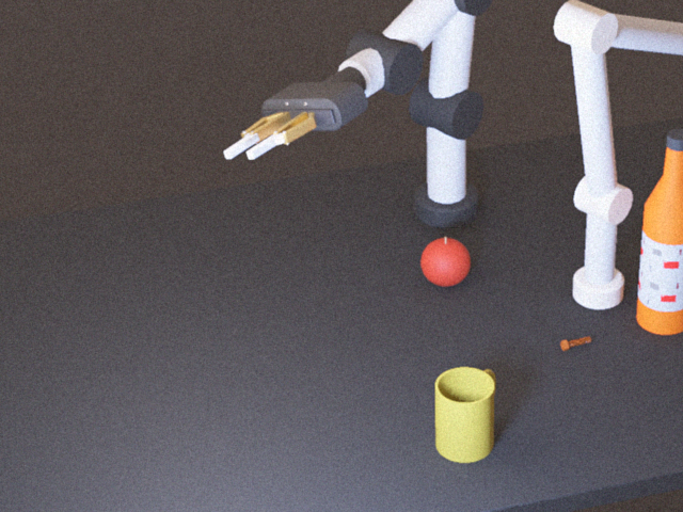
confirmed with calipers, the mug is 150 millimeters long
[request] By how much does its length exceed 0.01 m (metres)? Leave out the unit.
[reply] 0.14
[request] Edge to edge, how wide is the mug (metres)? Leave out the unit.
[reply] 0.09
